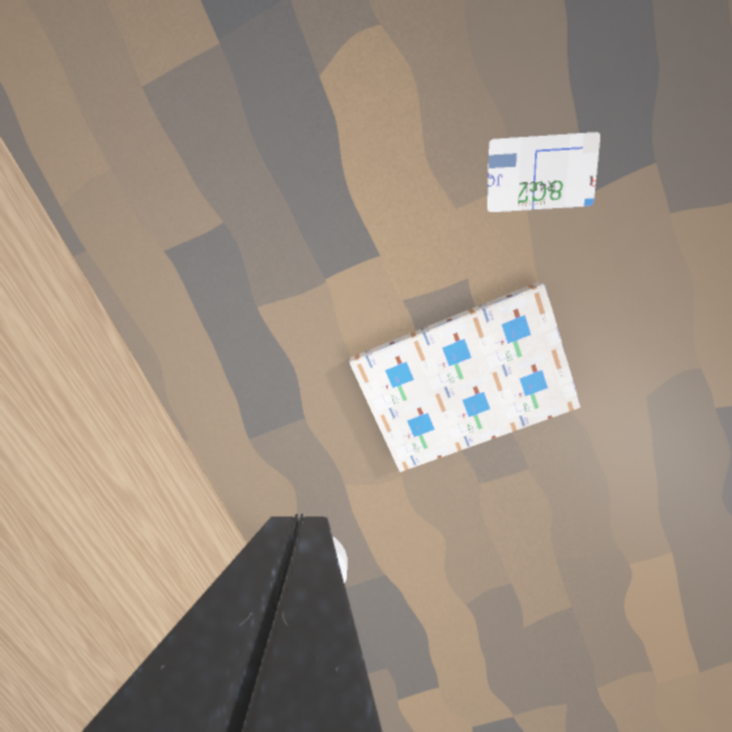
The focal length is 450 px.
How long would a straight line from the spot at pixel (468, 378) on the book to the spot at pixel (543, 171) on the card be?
17.9 cm
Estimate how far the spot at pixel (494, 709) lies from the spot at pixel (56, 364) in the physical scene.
123.4 cm
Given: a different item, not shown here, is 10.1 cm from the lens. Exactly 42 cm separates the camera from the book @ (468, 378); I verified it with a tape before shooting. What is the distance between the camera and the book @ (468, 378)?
42 cm
